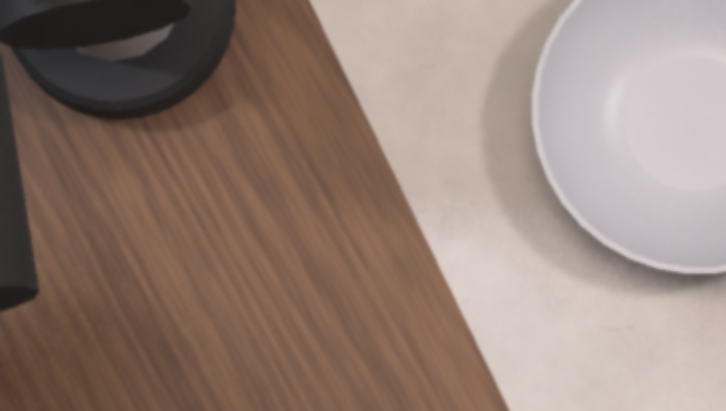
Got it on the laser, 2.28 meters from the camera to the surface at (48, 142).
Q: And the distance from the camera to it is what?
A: 2.28 meters
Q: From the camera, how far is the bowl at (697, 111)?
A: 2.26 meters
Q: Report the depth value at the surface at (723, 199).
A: 2.25 meters
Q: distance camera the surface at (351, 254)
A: 2.26 meters
